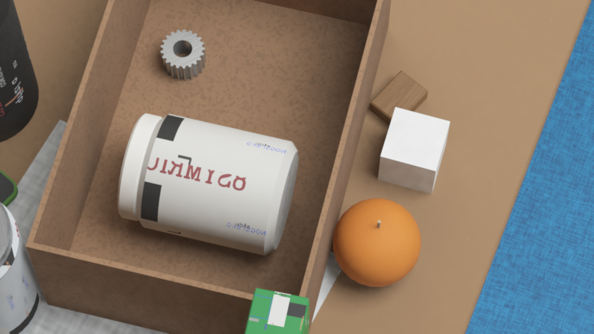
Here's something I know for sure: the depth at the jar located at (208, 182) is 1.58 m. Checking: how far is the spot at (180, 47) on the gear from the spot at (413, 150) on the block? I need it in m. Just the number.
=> 0.26
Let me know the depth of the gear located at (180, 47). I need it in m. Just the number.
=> 1.74
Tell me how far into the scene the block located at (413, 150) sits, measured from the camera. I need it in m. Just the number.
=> 1.66
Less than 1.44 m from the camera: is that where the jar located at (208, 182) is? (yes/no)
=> no
